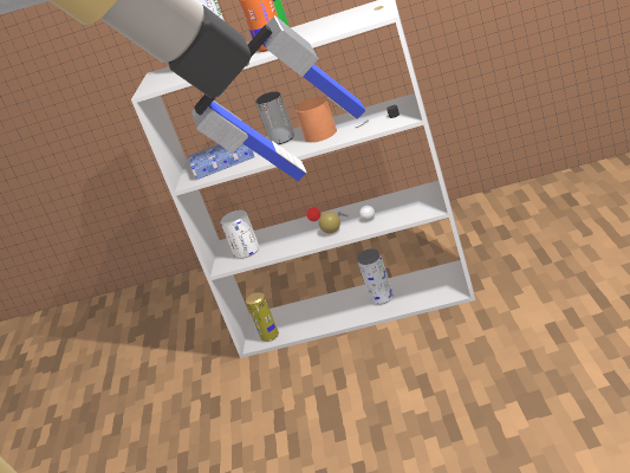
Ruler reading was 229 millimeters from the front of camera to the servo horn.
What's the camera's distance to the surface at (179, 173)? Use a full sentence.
The surface at (179, 173) has a depth from the camera of 2362 millimeters.
